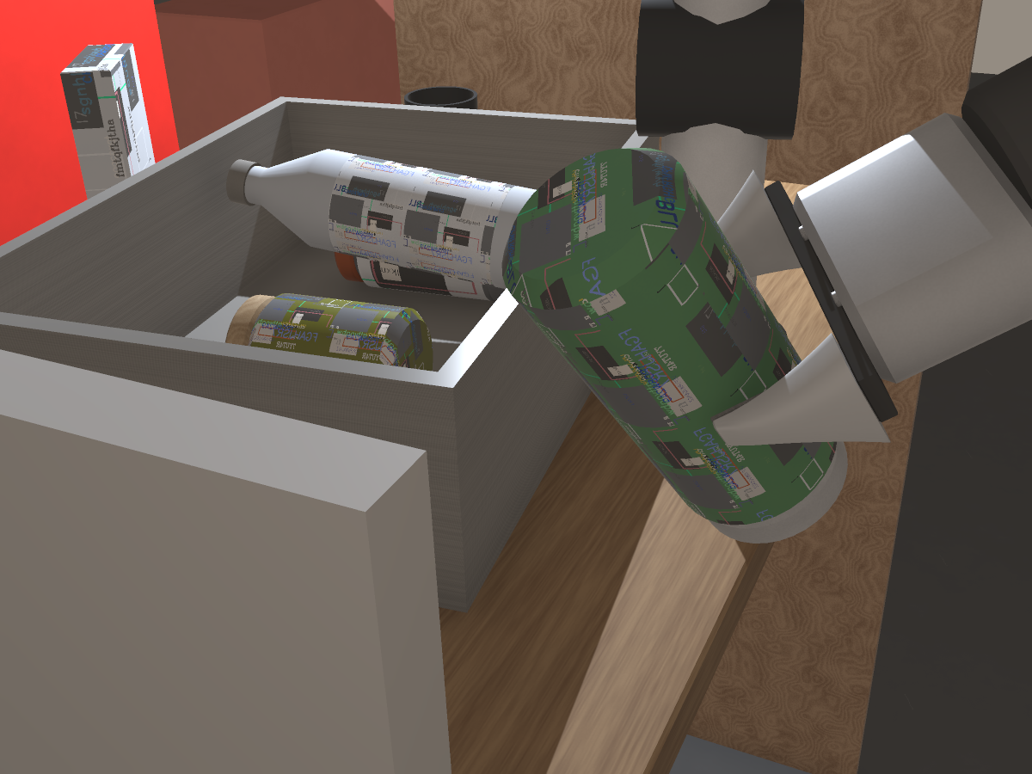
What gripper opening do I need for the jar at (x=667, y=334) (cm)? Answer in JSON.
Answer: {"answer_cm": 6}
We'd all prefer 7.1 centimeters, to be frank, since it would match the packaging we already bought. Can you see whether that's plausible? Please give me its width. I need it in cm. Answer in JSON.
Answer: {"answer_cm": 6}
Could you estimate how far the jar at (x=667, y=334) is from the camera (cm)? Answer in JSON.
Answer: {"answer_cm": 33.6}
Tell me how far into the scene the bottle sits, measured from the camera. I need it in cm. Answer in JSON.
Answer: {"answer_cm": 73.7}
